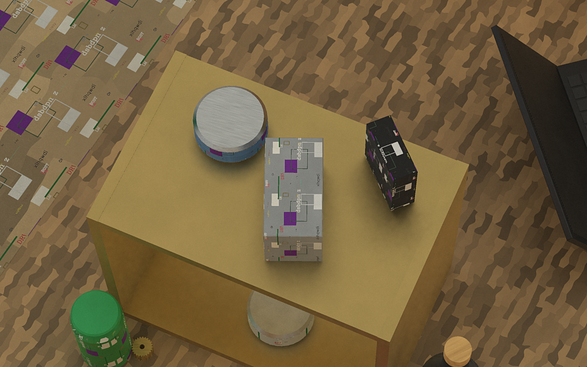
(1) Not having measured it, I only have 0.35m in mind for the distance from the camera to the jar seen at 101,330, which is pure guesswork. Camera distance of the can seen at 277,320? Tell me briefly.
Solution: The can seen at 277,320 sits about 2.23m away.
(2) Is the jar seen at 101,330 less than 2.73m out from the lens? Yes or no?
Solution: Yes
